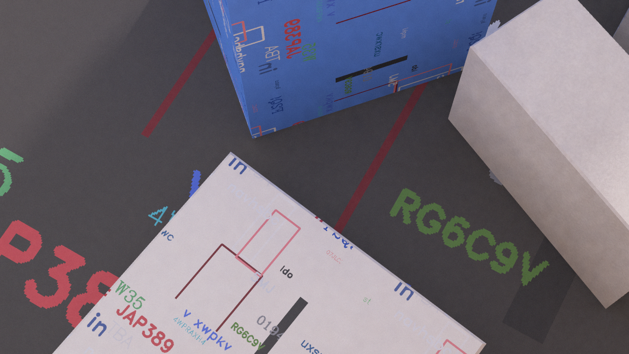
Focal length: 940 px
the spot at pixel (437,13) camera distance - 25 centimeters
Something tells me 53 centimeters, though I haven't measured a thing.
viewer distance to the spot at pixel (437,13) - 25 centimeters
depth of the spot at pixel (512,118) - 24 centimeters
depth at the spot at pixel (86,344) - 23 centimeters
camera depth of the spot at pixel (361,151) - 28 centimeters
